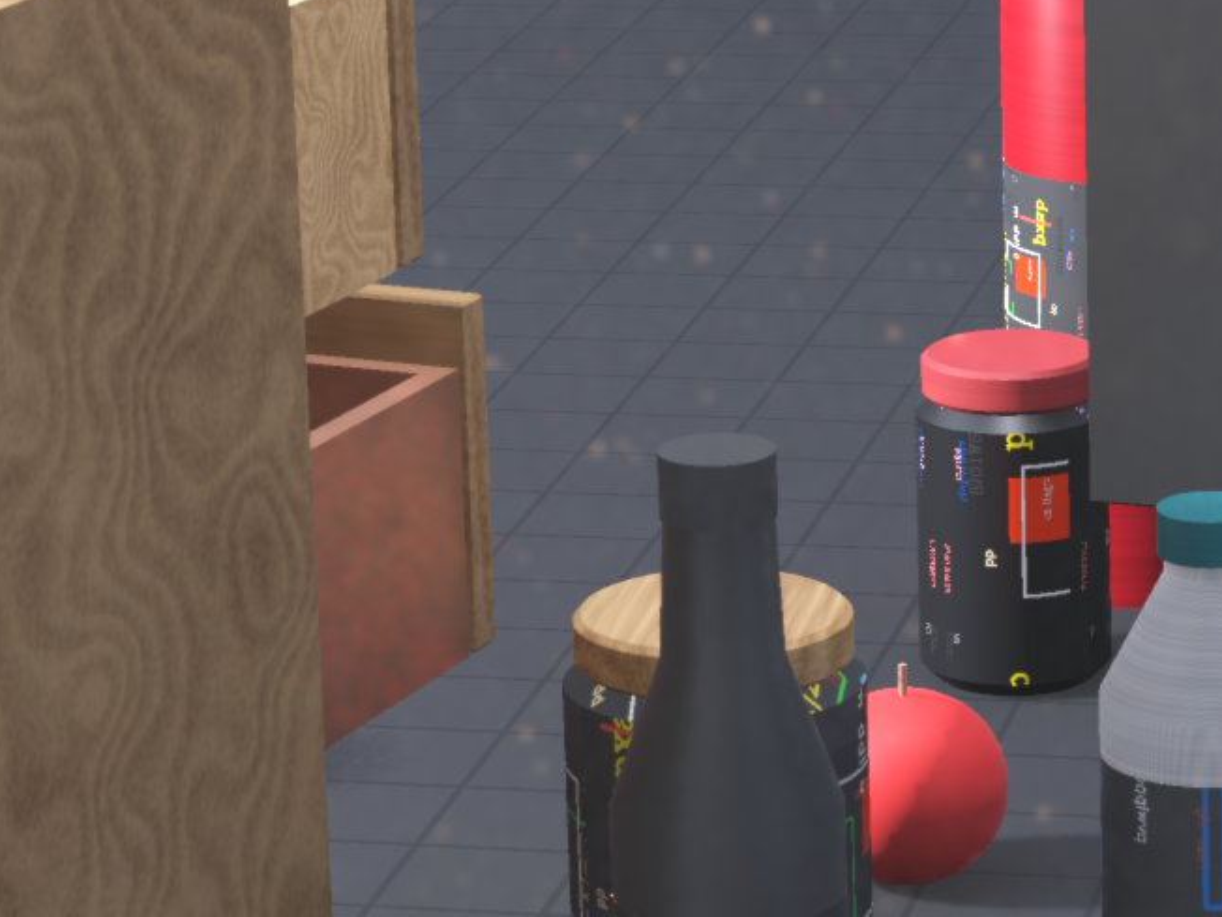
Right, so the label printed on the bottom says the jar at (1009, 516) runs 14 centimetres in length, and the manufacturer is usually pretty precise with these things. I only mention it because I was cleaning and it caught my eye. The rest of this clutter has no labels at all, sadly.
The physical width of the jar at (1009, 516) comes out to 7 centimetres.
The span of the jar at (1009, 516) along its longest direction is 14 centimetres.
